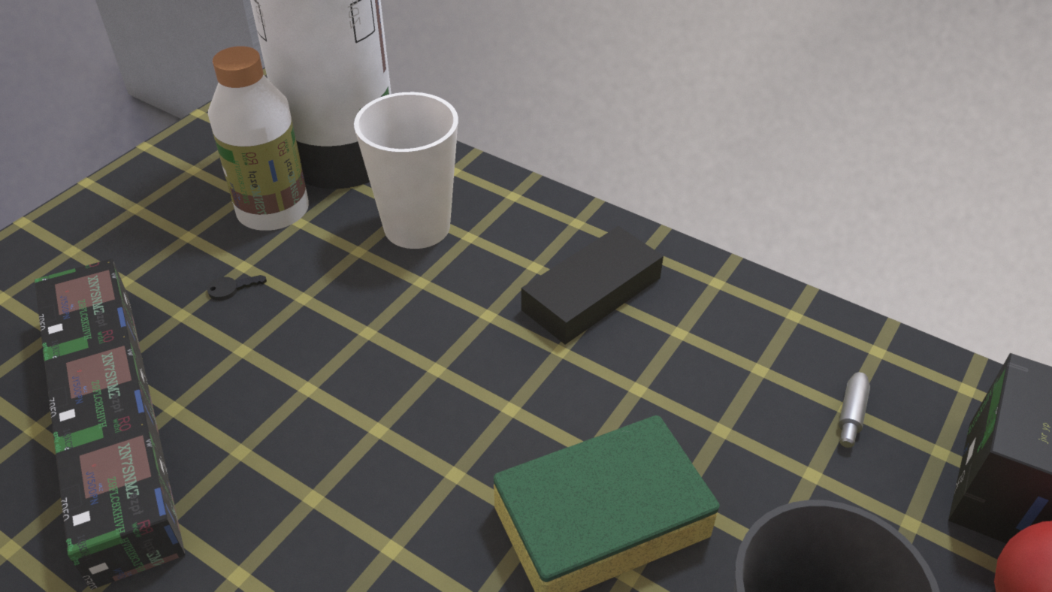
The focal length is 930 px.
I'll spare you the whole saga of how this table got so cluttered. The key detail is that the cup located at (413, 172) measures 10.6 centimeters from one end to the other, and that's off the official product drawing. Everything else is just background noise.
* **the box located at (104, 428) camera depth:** 50.4 centimeters
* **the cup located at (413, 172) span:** 10.6 centimeters
